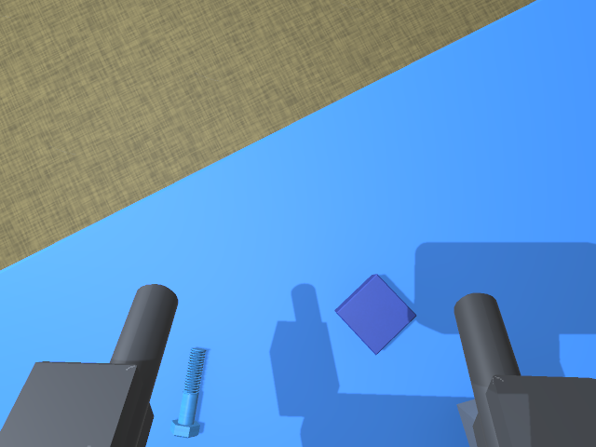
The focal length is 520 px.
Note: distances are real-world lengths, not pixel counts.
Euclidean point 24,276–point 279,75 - 992 millimetres
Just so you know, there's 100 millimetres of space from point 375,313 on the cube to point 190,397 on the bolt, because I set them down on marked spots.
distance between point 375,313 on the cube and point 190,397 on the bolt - 100 millimetres
